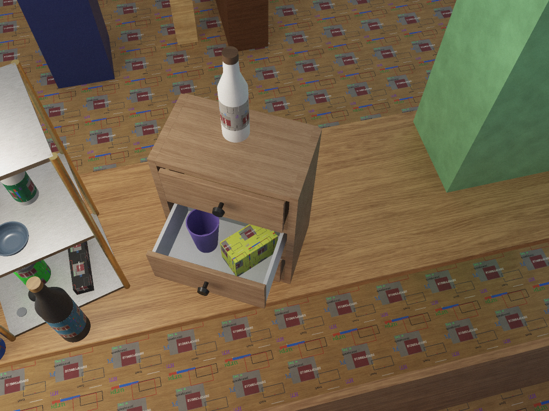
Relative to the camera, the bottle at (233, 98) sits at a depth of 107.1 centimeters.
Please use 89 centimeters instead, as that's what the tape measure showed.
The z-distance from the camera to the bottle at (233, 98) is 89 centimeters.
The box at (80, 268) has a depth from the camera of 122.2 centimeters.
